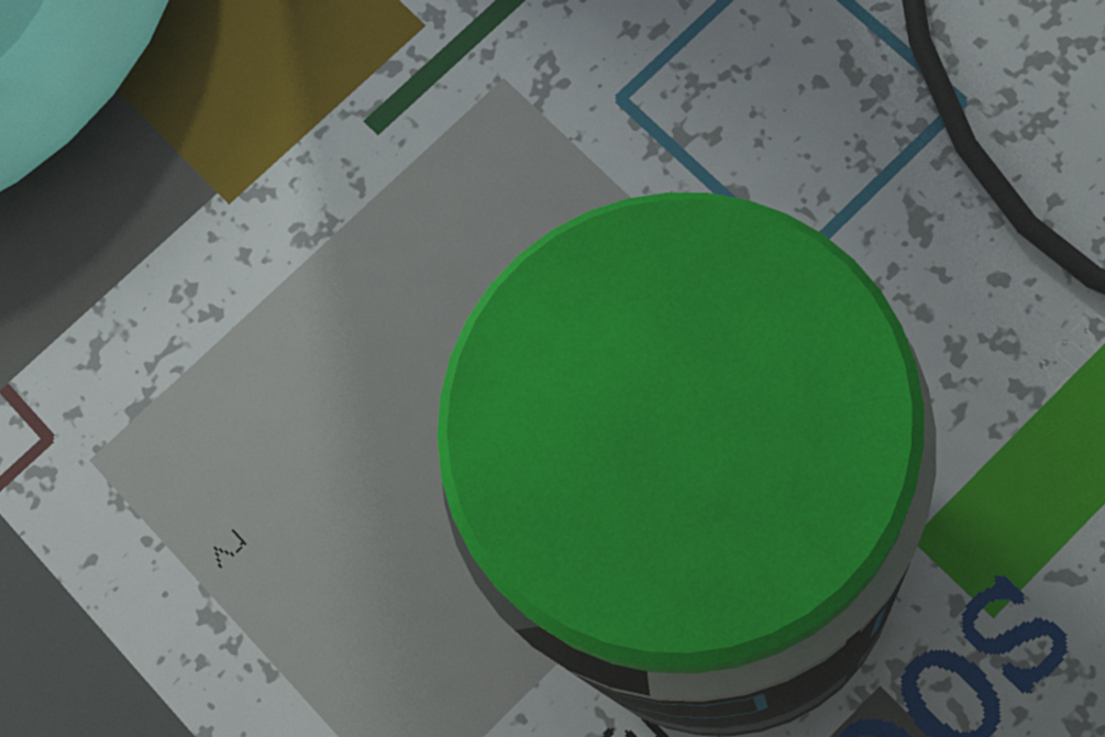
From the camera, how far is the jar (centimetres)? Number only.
25.8
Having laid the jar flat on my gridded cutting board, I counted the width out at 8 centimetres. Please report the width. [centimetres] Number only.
8
